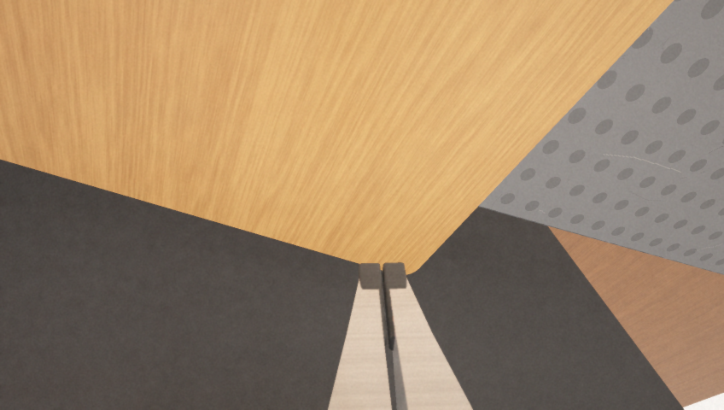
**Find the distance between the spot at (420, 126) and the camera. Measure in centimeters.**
Roughly 17.3 cm.

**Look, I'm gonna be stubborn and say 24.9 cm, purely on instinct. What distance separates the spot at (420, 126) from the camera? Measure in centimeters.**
Roughly 17.3 cm.

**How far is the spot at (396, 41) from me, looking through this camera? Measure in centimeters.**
Roughly 14.5 cm.

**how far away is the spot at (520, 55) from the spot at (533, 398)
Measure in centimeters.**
Roughly 43.2 cm.

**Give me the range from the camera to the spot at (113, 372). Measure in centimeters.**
Roughly 27 cm.

